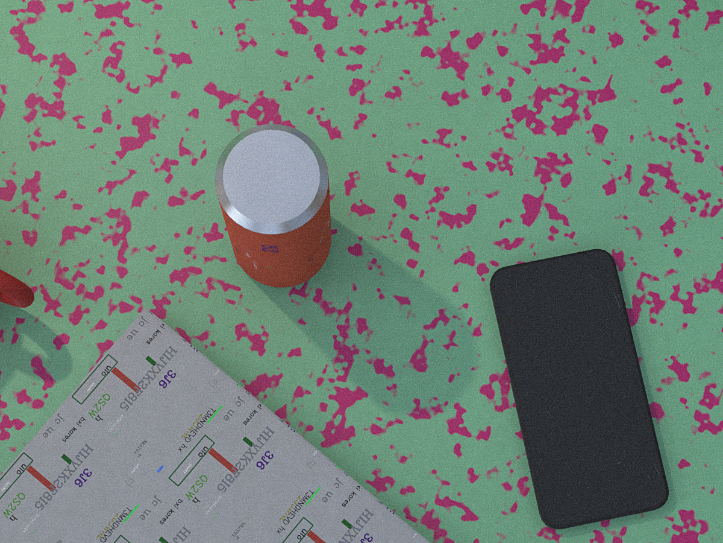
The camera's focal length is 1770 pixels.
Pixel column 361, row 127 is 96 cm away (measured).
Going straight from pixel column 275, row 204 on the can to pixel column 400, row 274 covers 14.7 cm.
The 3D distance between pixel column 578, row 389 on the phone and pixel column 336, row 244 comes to 15 cm.
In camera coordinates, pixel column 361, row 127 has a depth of 96 cm.
